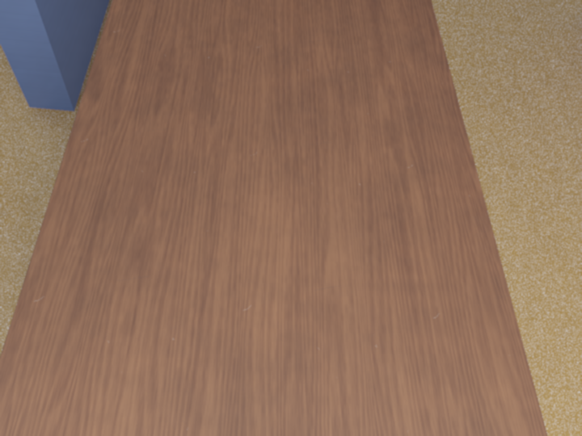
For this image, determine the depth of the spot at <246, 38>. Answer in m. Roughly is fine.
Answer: 0.68m
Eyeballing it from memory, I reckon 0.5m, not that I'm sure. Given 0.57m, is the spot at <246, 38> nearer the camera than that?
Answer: nope
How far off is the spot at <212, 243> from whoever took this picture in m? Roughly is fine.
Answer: 0.5m
